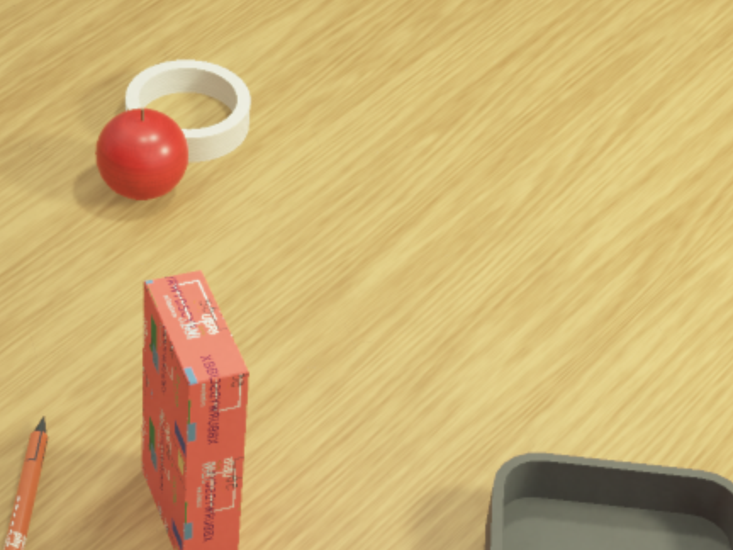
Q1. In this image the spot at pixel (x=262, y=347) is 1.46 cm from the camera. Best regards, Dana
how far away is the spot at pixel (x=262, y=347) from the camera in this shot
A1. That 1.46 cm doesn't fit this picture. I'd estimate 1.46 m.

